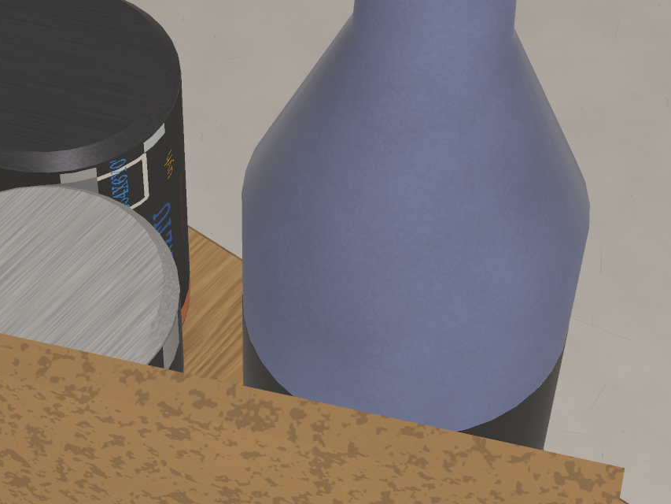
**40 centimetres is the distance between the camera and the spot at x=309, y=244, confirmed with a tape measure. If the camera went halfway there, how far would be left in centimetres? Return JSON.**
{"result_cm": 20}

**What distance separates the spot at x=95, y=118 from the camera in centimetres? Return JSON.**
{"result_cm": 54.1}

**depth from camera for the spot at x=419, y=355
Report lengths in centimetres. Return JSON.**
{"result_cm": 40.5}

